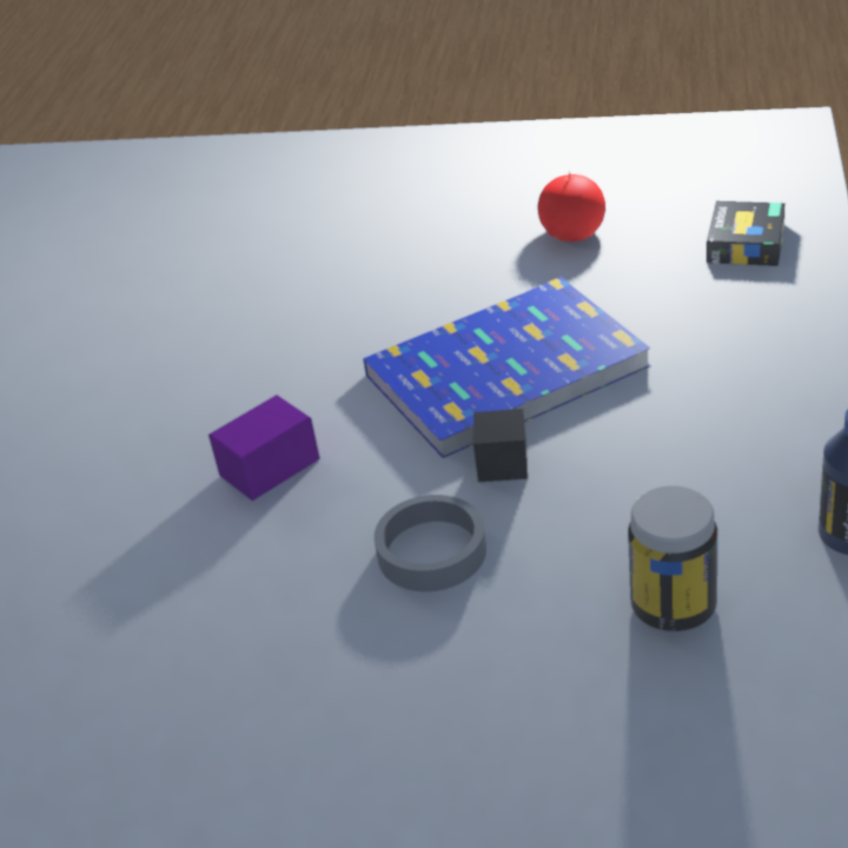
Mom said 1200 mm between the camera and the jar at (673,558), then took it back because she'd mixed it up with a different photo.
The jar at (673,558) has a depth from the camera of 1053 mm.
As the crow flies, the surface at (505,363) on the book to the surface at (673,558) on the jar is 366 mm.
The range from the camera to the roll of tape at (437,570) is 1154 mm.
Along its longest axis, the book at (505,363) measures 233 mm.
